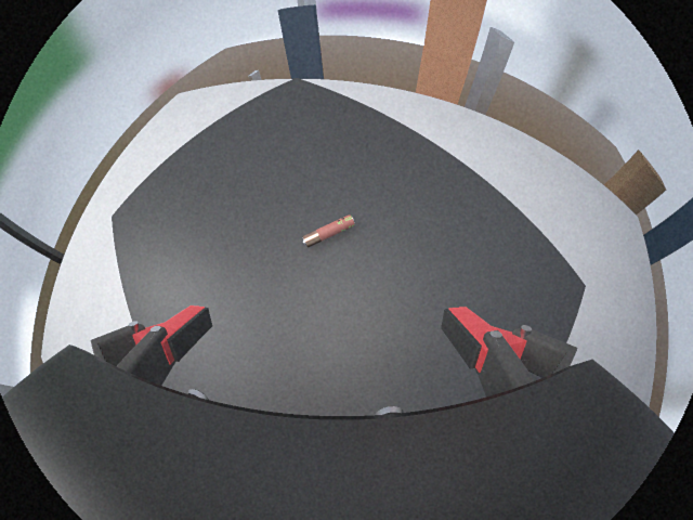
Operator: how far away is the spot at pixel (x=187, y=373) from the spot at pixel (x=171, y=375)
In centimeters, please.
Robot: 2.2
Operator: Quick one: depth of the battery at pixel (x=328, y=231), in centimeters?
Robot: 18.6
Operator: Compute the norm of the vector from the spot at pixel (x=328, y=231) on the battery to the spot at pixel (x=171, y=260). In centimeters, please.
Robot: 17
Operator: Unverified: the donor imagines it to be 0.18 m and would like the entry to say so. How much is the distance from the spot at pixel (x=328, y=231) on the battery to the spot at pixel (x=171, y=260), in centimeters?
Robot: 17
